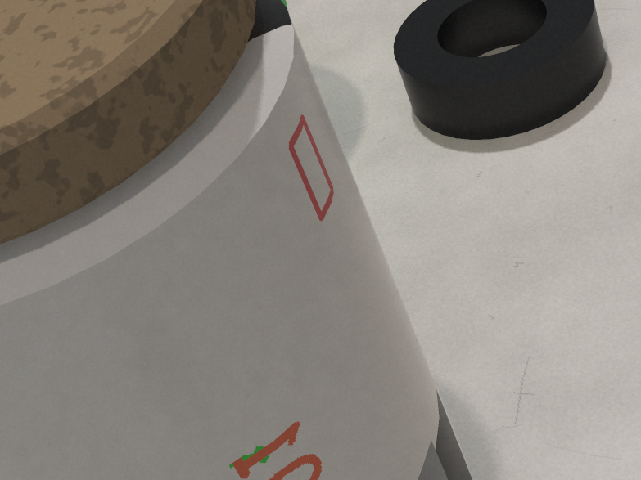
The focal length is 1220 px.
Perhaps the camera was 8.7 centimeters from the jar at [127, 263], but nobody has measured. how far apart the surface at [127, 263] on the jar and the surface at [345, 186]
4.7 centimeters
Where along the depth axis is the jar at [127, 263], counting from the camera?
15.5 centimeters
